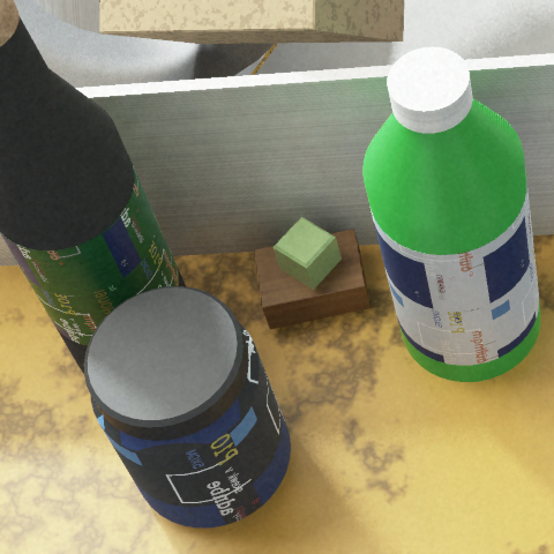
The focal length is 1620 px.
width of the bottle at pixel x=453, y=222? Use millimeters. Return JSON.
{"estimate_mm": 61}

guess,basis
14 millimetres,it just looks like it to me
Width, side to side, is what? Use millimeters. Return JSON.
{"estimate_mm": 61}

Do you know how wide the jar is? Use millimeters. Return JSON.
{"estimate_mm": 66}

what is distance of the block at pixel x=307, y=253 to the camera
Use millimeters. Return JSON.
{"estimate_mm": 714}

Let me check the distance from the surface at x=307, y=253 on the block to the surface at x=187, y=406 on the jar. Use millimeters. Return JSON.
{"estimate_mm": 122}

